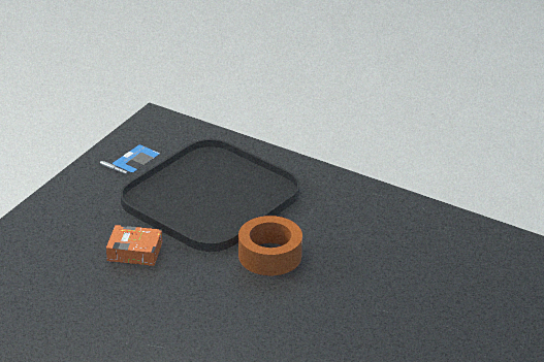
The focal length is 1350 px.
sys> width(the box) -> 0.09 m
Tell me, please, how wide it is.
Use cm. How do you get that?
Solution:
Actual size ≈ 9.0 cm, as given
No estimate is needed, so the answer is 9.0 cm.
